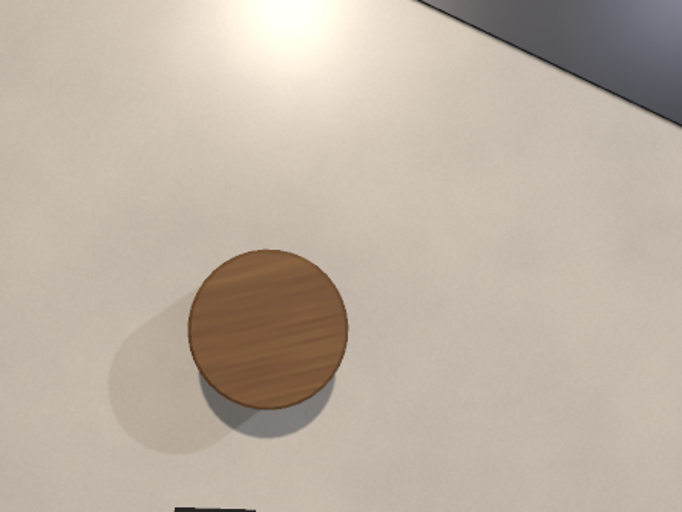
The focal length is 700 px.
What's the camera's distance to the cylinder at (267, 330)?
It's about 16 cm away.
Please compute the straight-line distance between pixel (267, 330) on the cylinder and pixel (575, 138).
I get 10 cm.
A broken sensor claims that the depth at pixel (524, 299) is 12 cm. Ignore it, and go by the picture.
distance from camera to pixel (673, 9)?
Roughly 20 cm from the viewpoint.
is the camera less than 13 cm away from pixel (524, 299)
no
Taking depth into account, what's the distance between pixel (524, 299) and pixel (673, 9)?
I get 9 cm.
